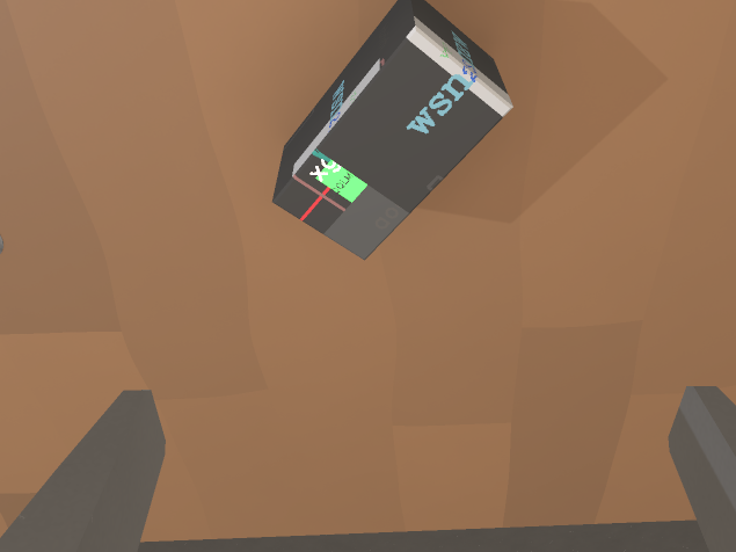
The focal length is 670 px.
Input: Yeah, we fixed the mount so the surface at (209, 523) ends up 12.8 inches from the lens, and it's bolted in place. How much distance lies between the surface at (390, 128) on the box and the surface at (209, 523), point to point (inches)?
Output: 9.4 inches
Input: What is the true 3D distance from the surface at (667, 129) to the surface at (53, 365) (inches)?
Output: 9.1 inches
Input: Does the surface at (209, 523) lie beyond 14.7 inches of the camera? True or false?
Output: False
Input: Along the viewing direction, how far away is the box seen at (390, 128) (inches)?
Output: 6.4 inches
